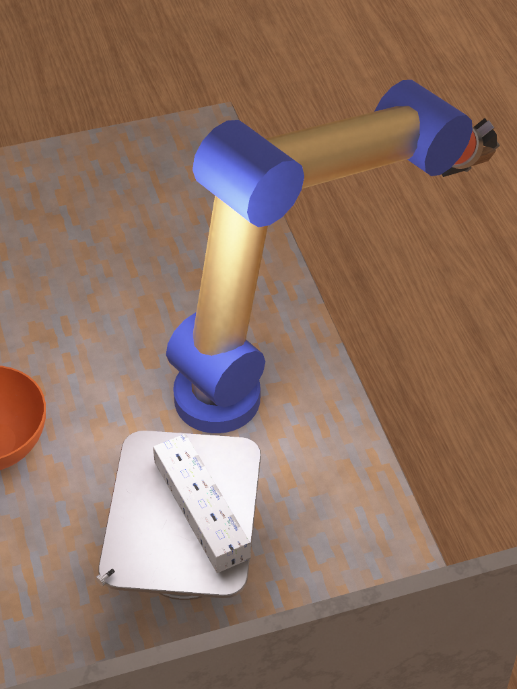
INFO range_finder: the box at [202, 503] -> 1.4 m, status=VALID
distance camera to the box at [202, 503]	1.4 m.
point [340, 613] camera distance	1.2 m.
